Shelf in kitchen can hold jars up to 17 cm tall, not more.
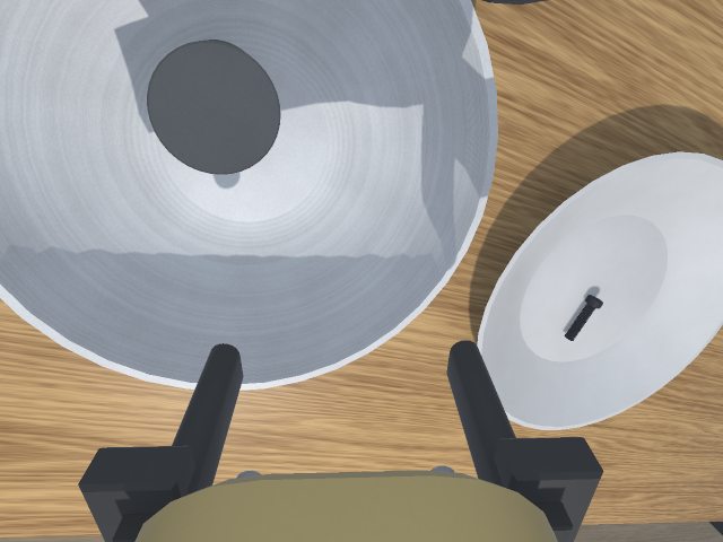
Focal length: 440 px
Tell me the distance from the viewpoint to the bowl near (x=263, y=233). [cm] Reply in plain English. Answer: The z-distance from the camera to the bowl near (x=263, y=233) is 18.7 cm.
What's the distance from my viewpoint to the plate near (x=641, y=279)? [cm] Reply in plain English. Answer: The range from the camera to the plate near (x=641, y=279) is 26.5 cm.
